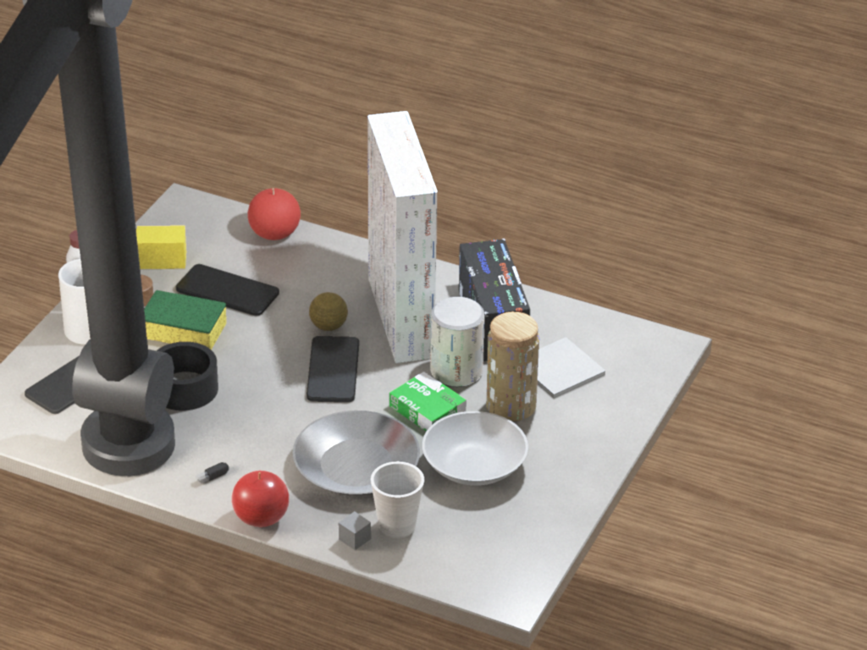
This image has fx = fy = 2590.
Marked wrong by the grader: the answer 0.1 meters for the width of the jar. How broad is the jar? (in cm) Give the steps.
Distance ≈ 355.5 cm
Edges: (488, 366), (538, 367)
Span in the image = √((538 − 488)² + (367 − 366)²) = 50 px
Actual span = distance × span in the image / focal length = 355.5 × 50 / 2590 = 6.9 cm
